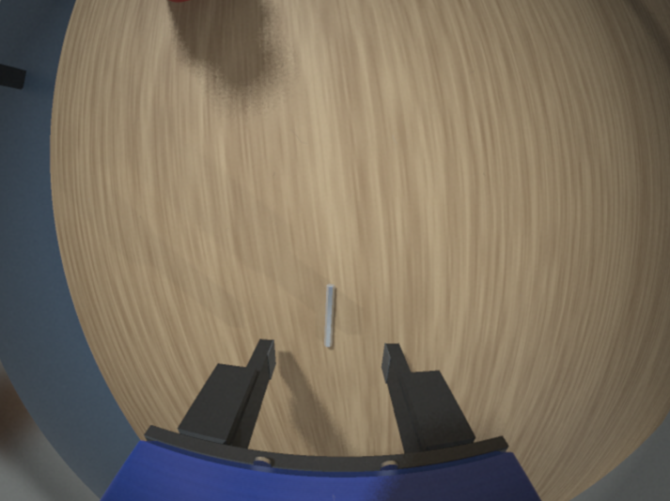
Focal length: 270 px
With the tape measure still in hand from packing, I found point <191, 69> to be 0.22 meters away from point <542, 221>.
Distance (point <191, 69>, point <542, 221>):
0.22 meters.
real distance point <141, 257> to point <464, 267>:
0.185 meters.
